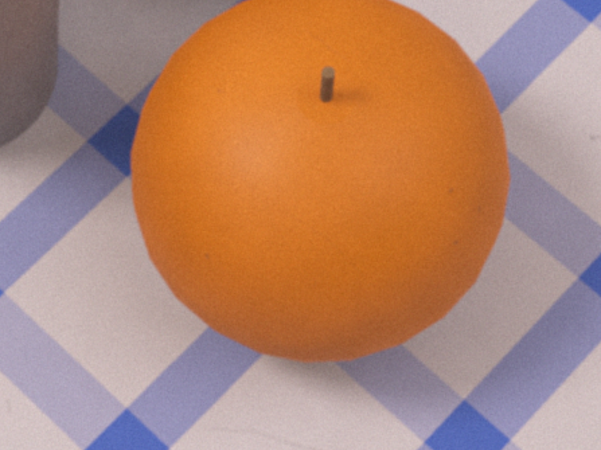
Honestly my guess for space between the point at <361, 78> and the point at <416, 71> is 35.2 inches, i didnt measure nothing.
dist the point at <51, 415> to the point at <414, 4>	5.4 inches
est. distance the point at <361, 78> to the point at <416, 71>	0.5 inches
